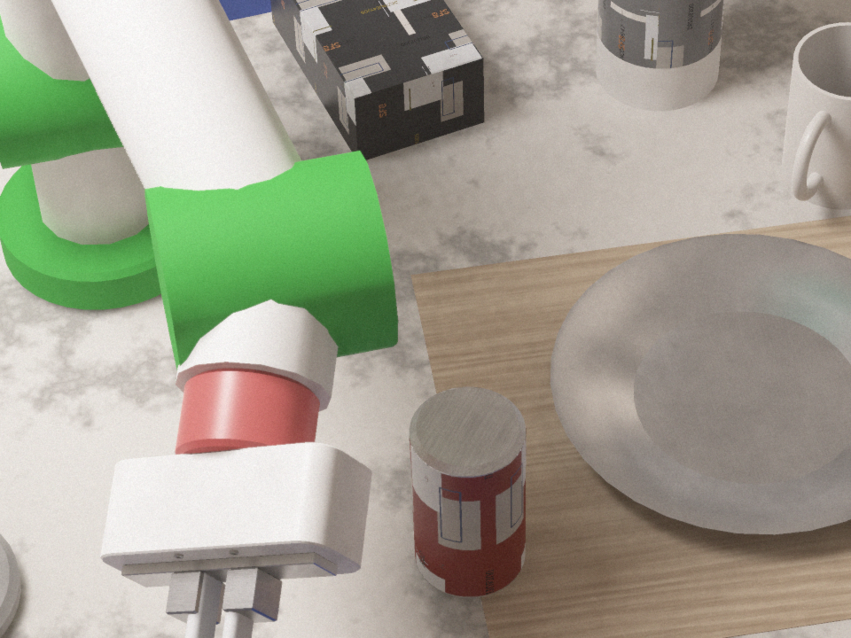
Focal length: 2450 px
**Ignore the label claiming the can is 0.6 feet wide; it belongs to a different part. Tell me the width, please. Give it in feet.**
The can: about 0.2 feet.

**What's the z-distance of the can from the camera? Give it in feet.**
Maybe 4.5 feet.

